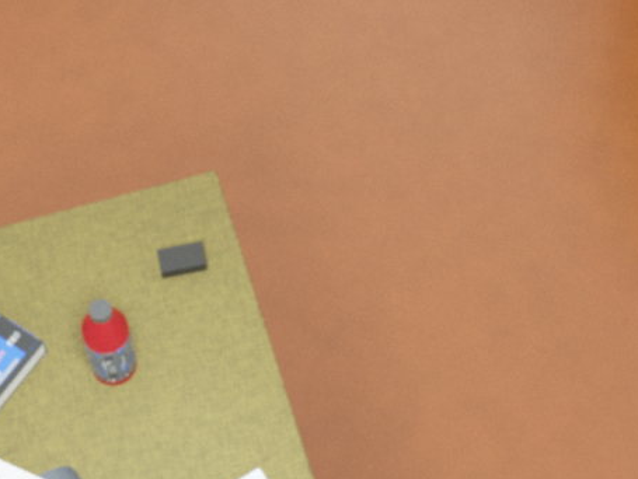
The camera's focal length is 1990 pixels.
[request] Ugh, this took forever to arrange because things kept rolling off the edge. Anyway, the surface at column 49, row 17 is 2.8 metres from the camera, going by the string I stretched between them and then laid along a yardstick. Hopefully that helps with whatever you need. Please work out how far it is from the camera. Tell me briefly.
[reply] It's 2.8 metres, as stated.
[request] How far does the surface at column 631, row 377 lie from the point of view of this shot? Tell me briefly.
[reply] 2.53 metres from the camera.
